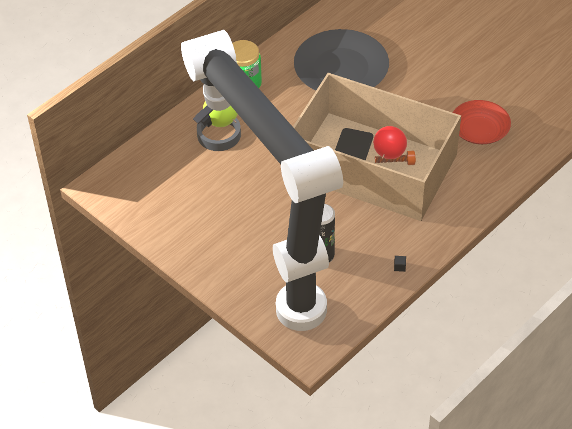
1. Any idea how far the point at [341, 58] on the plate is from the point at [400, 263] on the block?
Around 61 cm, point to point.
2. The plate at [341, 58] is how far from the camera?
The plate at [341, 58] sits about 316 cm away.
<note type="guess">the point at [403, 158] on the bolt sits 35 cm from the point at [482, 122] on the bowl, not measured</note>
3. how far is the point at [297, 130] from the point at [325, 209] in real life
Straight line: 25 cm.
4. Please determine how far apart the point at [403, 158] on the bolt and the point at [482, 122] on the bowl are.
22 cm
